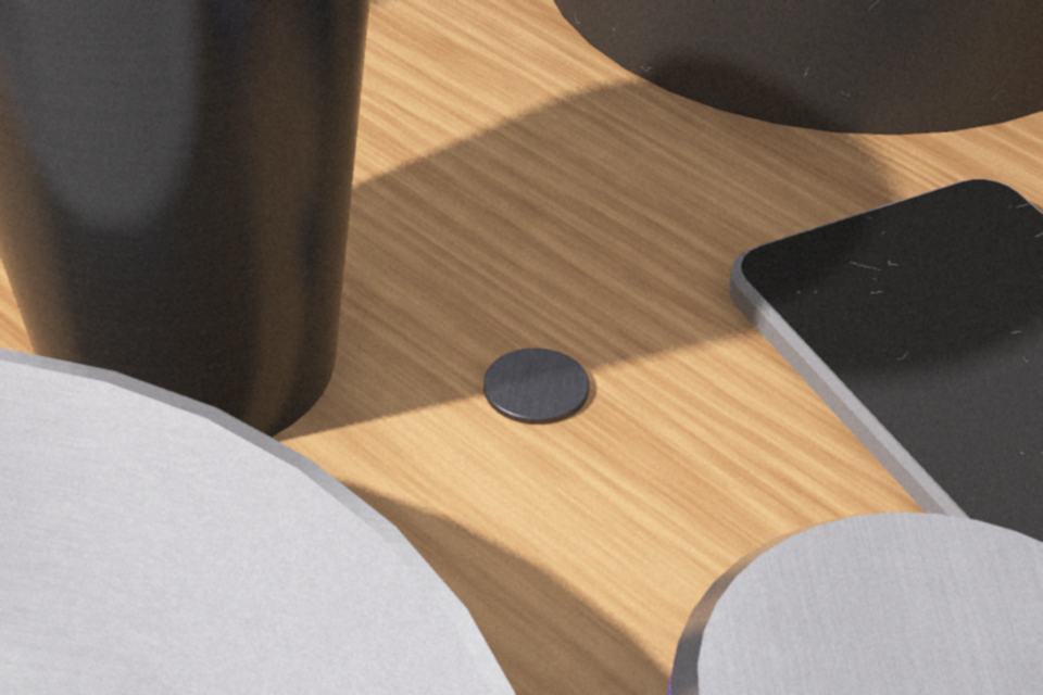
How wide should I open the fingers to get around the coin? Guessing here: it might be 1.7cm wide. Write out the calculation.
Distance ≈ 40.9 cm
Opposite edges: (484, 386), (588, 386)
Apparent span = 588 − 484 = 104 px
Focal length ≈ 1990 px
Actual span = distance × apparent span / focal length = 40.9 × 104 / 1990 = 2.1 cm
